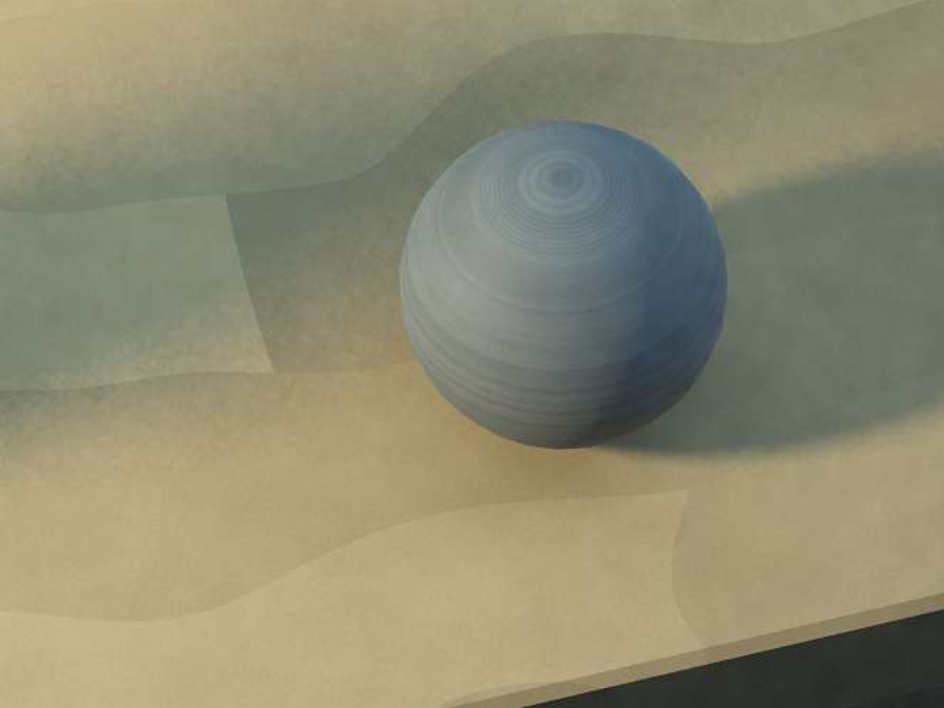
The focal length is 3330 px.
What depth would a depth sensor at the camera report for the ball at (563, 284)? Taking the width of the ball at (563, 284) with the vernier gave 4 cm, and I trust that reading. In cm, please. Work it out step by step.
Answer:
Actual span = 4.0 cm (your figure)
Edges: (447, 400), (679, 168)
Span in the image = √((679 - 447)² + (400 - 168)²) = 328 px
Distance from the camera = focal length · actual span / span in the image = 3330 · 4.0 / 328 = 40.6 cm
